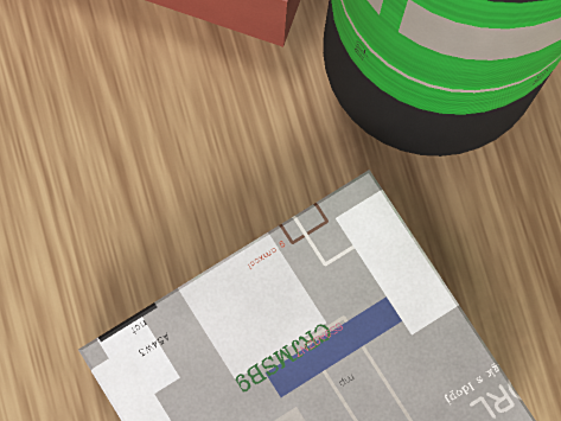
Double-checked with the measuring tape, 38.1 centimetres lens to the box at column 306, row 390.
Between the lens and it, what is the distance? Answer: 38.1 centimetres.
